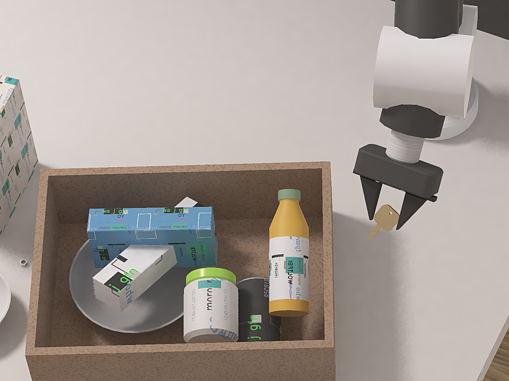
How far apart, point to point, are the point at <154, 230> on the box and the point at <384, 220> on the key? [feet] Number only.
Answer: 1.3
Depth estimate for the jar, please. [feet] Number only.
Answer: 9
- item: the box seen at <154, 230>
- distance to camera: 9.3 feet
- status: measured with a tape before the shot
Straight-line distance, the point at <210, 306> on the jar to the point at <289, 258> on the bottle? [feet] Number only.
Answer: 0.4
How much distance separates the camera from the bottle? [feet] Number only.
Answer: 9.2
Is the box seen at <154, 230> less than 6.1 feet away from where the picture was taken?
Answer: no
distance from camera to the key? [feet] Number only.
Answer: 8.4
